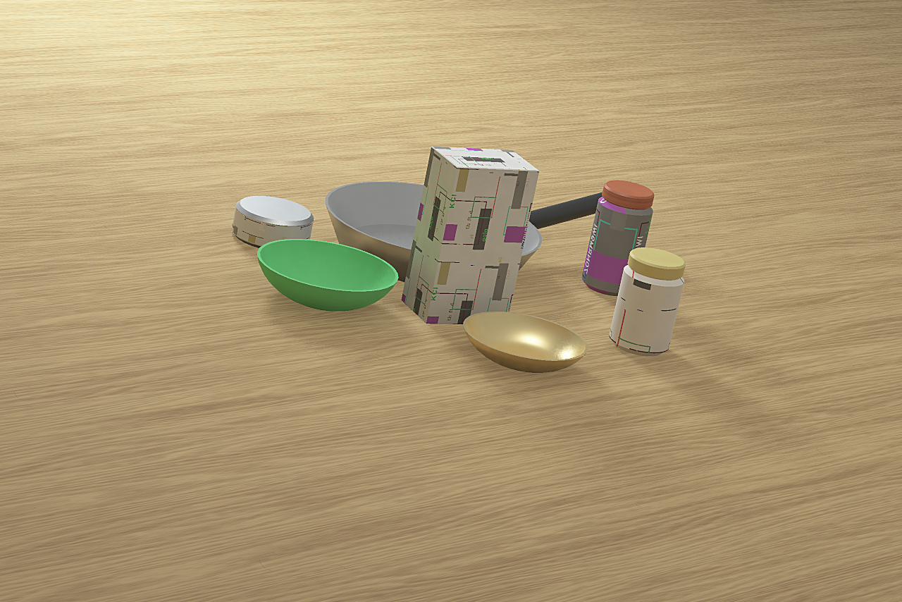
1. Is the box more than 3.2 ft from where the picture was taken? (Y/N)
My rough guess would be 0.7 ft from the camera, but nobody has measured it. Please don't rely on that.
Y.
